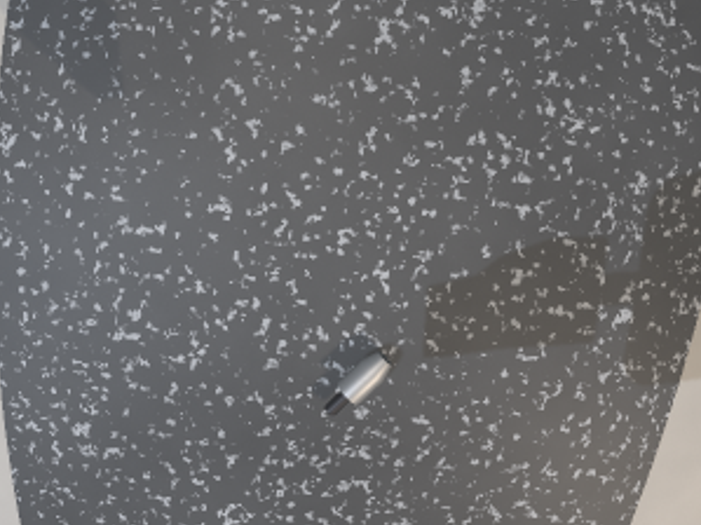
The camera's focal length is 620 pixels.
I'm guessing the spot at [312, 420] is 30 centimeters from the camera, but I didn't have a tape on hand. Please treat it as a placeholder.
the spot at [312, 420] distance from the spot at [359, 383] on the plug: 3.1 centimeters
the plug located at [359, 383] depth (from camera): 23 centimeters
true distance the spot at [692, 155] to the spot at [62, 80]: 25.1 centimeters
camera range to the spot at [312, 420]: 24.6 centimeters
